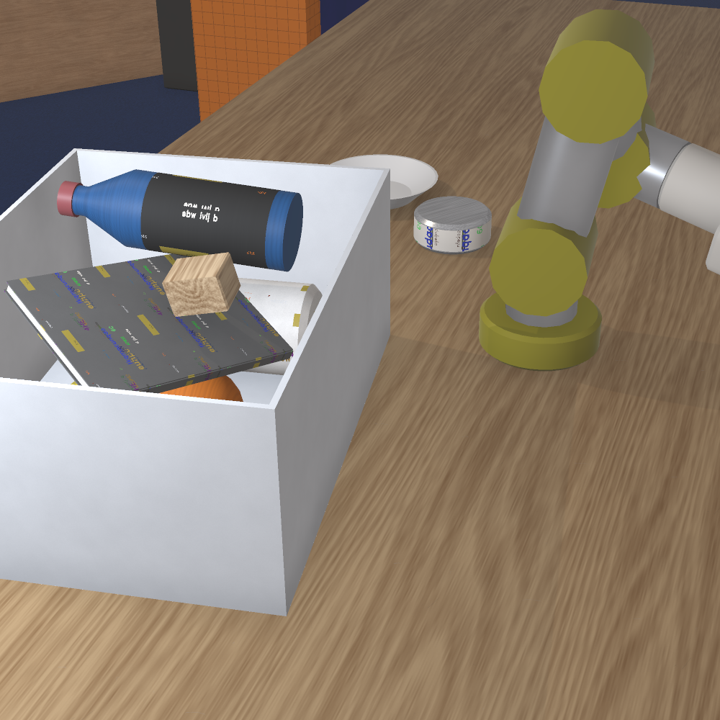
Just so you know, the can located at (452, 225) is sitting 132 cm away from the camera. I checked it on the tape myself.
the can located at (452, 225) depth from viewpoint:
132 cm
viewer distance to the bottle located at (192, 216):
102 cm
